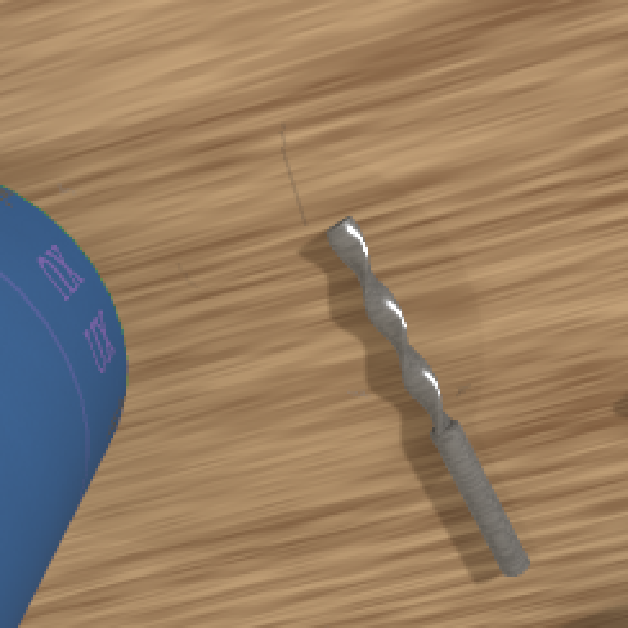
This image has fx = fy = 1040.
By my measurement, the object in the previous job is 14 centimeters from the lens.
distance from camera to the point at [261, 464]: 21.1 centimeters
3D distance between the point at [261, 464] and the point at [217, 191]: 5.6 centimeters
